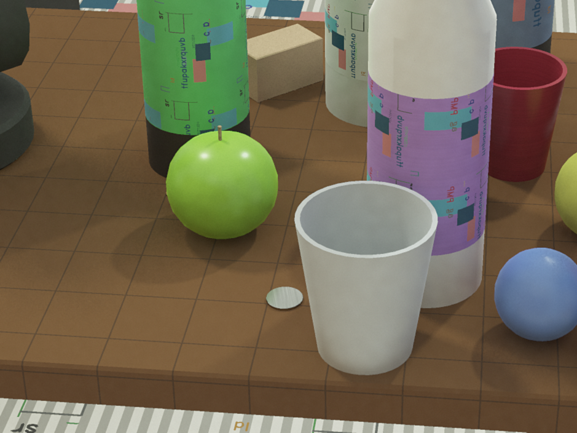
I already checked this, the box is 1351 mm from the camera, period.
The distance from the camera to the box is 1351 mm.
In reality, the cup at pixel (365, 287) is 83 mm wide.
